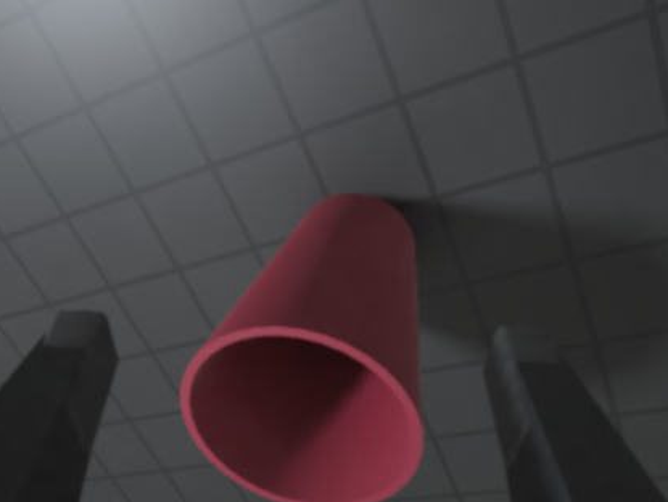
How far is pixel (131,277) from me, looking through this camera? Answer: 0.321 metres
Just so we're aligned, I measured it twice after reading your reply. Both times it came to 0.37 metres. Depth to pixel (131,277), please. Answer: 0.37 metres
